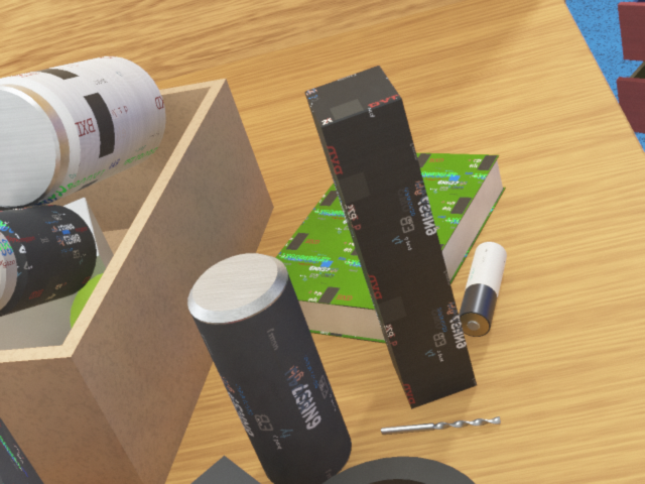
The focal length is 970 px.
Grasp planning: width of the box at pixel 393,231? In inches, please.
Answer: ~1.7 in
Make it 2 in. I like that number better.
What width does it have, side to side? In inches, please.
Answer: ~1.7 in
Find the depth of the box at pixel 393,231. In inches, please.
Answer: ~19.8 in
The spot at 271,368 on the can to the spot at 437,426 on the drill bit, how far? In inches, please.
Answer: ~4.6 in
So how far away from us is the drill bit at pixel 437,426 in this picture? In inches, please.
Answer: ~21.7 in
